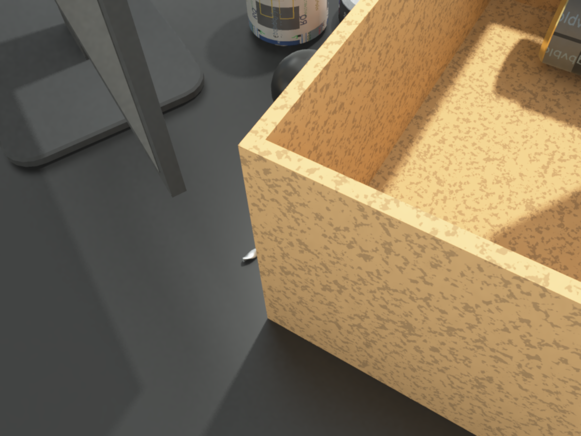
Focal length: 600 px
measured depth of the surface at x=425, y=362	0.3 m
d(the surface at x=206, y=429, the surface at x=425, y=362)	0.13 m
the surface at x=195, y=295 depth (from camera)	0.39 m
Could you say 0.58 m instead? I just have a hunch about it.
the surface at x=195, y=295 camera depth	0.39 m
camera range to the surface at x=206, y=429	0.35 m
